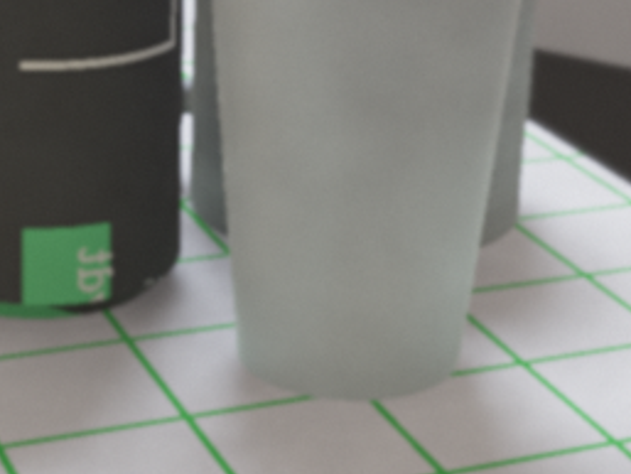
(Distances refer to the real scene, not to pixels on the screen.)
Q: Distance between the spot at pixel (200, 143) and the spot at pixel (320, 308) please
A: 0.103m
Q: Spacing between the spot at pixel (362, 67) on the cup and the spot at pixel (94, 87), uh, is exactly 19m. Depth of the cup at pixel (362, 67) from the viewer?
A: 0.357m
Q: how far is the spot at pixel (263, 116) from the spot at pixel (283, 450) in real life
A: 0.064m
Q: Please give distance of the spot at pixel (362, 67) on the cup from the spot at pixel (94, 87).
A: It looks closer to 0.068m, so I'd double-check that 19m.
